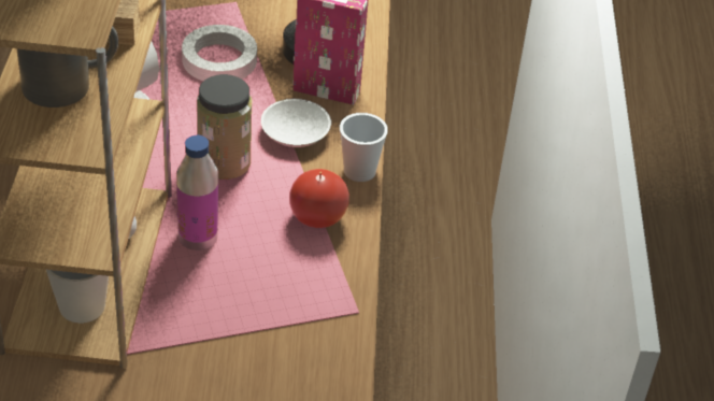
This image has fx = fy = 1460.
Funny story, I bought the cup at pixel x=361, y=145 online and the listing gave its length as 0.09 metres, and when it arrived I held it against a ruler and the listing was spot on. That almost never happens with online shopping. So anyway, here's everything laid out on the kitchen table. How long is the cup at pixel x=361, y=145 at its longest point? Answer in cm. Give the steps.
Actual span ≈ 9.0 cm (as stated)
There's nothing to calculate: the length is 9.0 cm.
